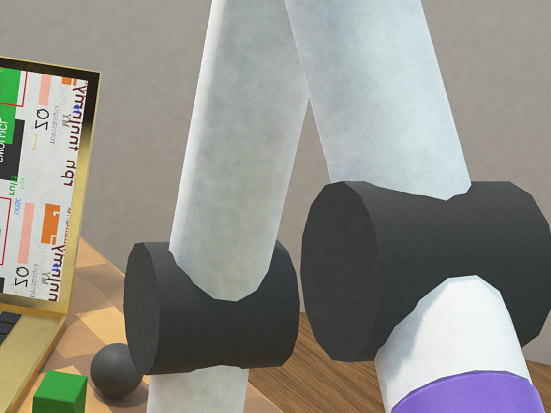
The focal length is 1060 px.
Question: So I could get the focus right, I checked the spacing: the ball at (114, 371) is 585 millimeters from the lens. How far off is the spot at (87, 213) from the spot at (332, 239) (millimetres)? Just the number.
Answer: 2038

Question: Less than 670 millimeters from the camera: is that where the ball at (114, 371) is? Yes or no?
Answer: Yes.

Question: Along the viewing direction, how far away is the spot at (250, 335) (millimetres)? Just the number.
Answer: 465

